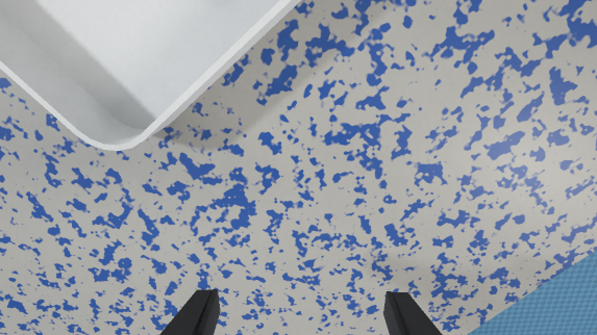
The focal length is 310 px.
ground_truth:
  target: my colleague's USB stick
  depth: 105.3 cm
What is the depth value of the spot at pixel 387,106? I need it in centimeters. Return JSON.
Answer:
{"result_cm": 17.2}
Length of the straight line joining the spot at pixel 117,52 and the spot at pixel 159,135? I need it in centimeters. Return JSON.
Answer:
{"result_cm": 4.7}
